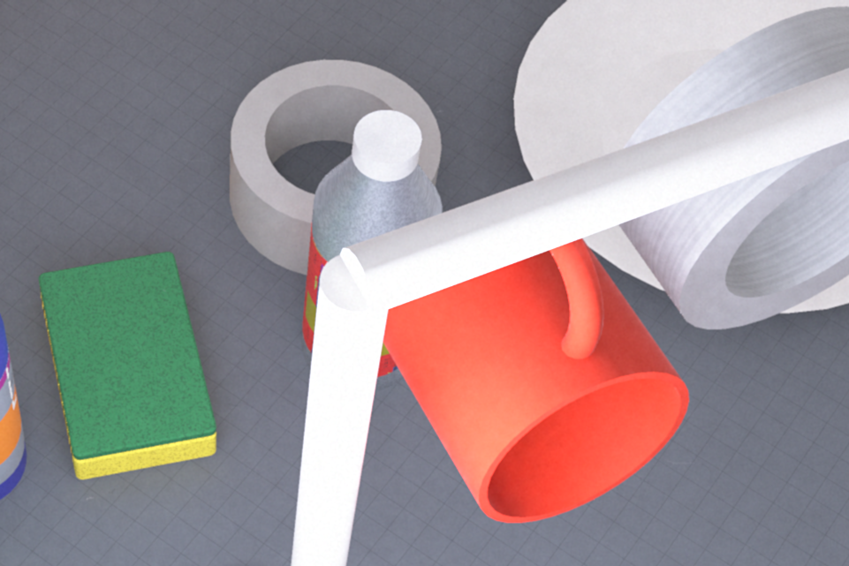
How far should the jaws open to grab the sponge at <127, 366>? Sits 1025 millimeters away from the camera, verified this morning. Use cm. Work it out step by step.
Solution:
Distance = 102.5 cm, as given
Opposite edges: (56, 378), (197, 350)
Size in the image = sqrt((197 - 56)^2 + (378 - 350)^2) = 144 px
Focal length: about 1780 px
Physical size = distance * size in the image / focal length = 102.5 * 144 / 1780 = 8.3 cm
